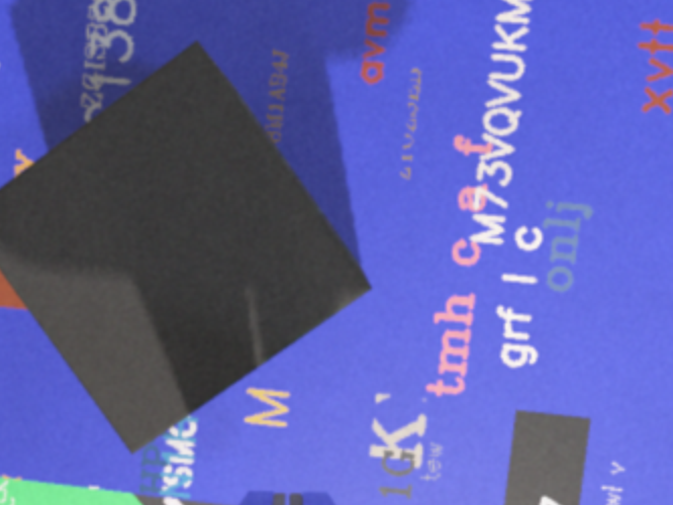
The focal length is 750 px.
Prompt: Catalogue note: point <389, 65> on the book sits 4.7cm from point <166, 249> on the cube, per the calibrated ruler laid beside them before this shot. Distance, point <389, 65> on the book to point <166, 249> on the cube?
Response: 4.7cm

